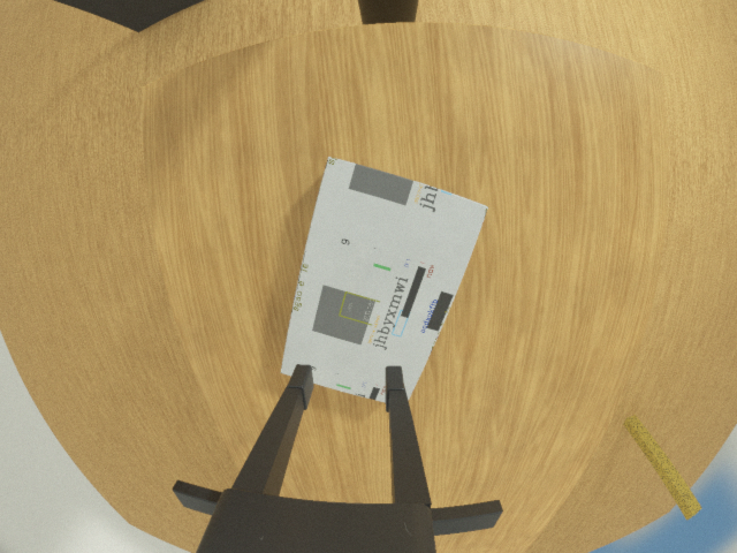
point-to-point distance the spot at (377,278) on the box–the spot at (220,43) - 48.9 in
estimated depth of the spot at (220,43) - 33.6 in
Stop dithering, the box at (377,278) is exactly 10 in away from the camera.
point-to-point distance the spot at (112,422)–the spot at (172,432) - 31 in
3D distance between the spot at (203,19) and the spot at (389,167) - 51.9 in
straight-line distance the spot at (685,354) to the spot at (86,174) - 143.4 in
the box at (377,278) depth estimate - 10 in
